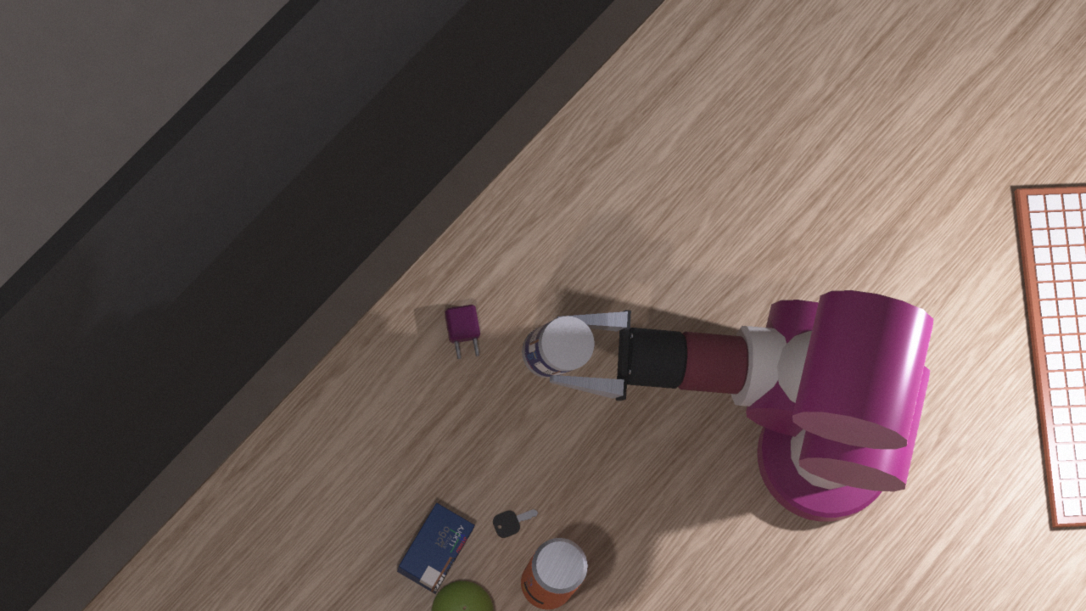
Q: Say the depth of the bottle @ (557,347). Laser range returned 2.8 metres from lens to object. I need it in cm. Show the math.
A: Depth ≈ 280.0 cm (your figure)
No estimate is needed, so the answer is 280.0 cm.
